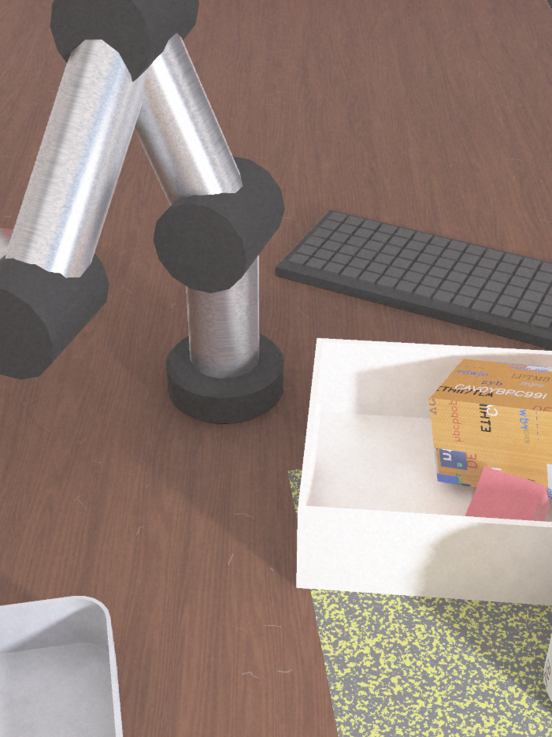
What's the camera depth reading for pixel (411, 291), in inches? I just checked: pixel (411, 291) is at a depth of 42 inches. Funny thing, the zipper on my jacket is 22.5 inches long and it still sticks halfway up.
That's given as 42 inches.

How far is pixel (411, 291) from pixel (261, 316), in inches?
It comes to 5.7 inches.

